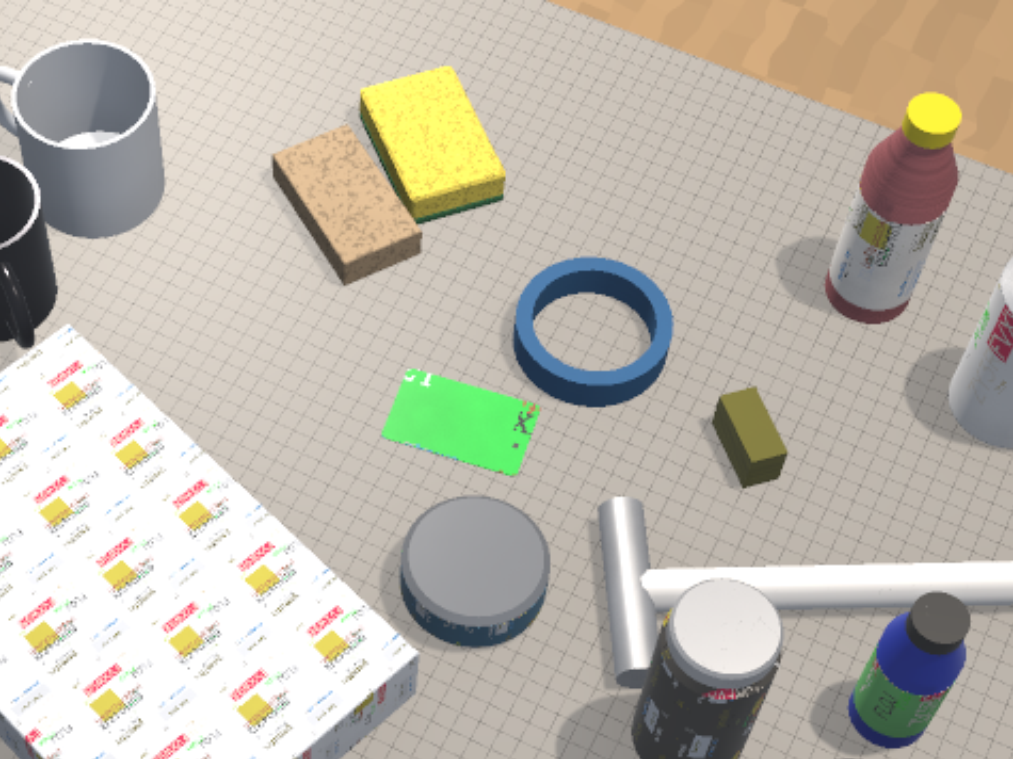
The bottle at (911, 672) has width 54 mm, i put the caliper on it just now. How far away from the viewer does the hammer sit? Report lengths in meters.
1.466 m
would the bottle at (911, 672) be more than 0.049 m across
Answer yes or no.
Yes
